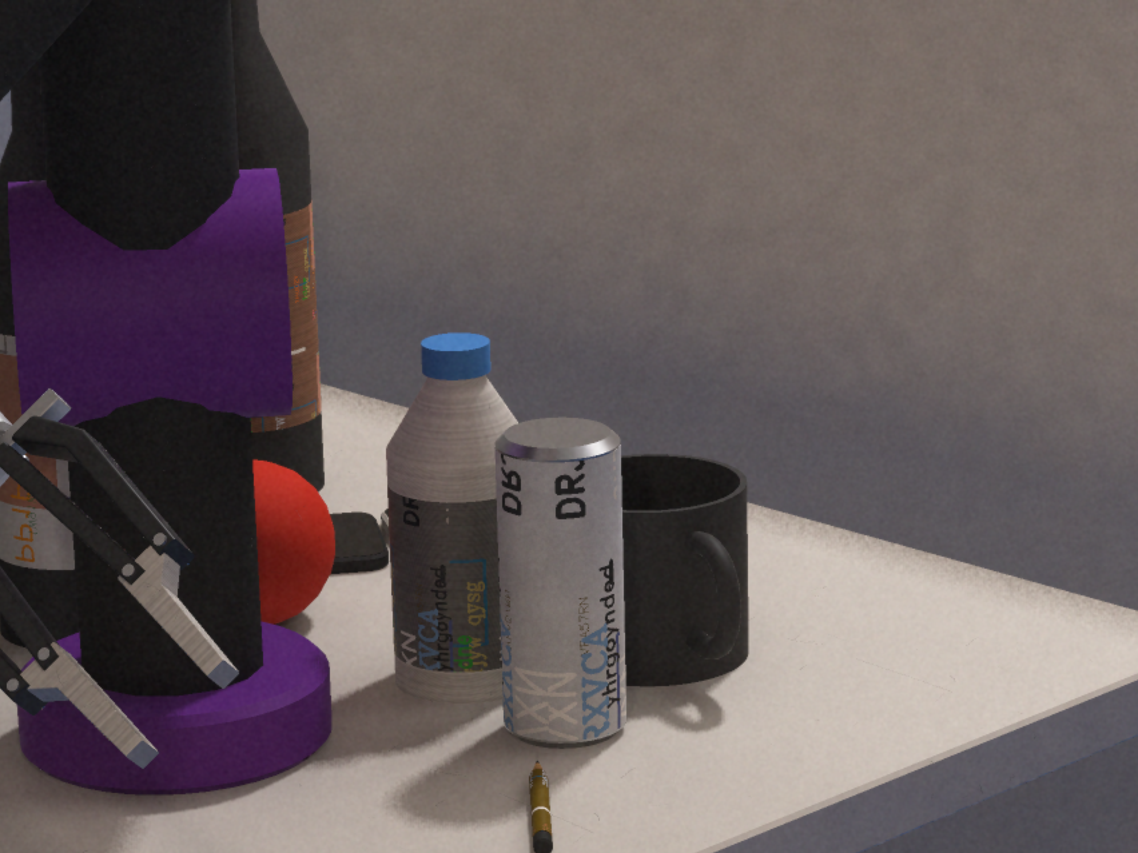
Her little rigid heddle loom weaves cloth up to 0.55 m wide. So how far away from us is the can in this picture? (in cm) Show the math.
Physical span ≈ 5.2 cm
Opposite edges: (499, 584), (622, 581)
Span in pixels = √((622 − 499)² + (584 − 581)²) = 123 px
Focal length ≈ 4050 px
Depth = focal length × physical span ÷ span in pixels = 4050 × 5.2 ÷ 123 = 171.2 cm
